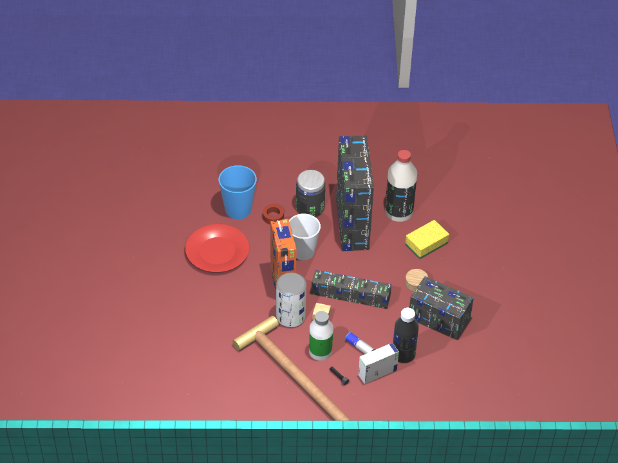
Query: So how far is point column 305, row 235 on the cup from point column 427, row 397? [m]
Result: 0.52m
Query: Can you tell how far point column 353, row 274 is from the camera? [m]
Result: 3.49m
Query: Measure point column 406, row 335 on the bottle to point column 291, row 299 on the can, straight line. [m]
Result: 0.27m
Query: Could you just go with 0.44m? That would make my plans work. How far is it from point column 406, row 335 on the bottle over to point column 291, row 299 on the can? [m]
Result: 0.27m
